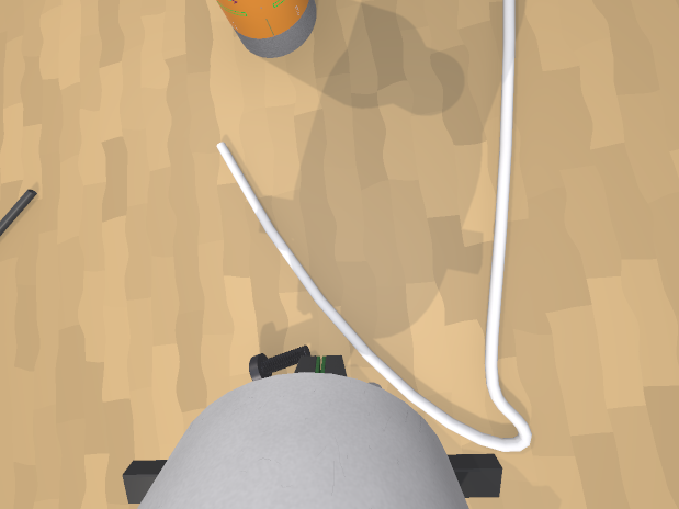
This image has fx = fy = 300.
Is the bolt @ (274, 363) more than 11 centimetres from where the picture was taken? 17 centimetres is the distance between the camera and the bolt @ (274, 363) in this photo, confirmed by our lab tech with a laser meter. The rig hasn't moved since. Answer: yes
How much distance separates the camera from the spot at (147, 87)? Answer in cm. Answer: 22
